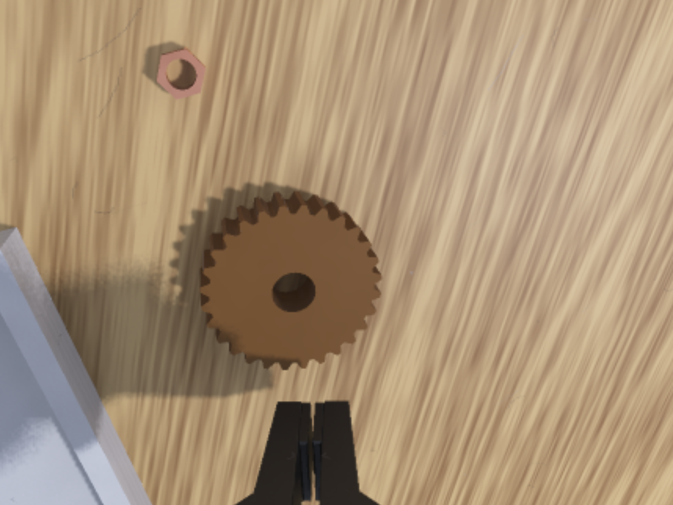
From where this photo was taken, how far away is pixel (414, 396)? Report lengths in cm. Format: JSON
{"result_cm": 18.9}

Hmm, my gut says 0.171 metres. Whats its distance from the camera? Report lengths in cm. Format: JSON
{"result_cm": 18.9}

